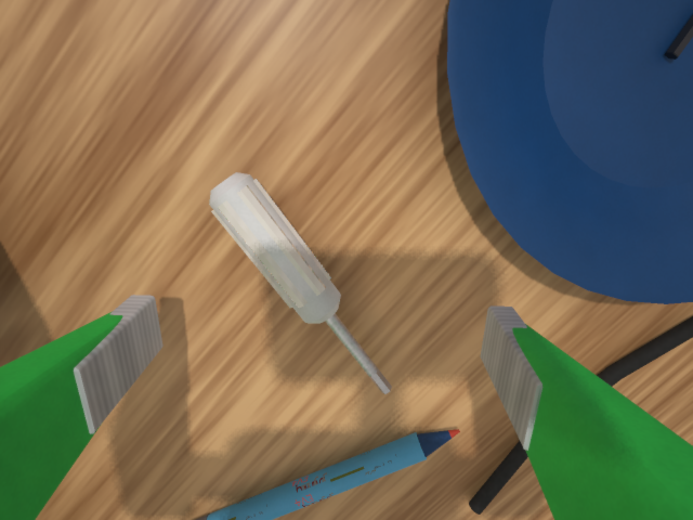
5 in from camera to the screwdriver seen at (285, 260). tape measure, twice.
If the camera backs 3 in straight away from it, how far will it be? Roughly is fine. 8 in
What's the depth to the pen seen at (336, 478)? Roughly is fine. 6 in
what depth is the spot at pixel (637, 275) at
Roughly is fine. 5 in
